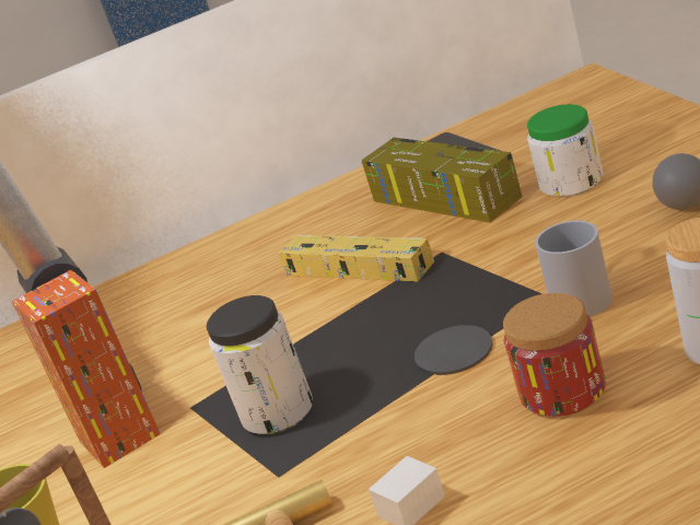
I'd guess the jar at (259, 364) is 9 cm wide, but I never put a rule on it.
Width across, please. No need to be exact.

Around 8 cm across.

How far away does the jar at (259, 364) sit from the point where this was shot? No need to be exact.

Roughly 130 cm.

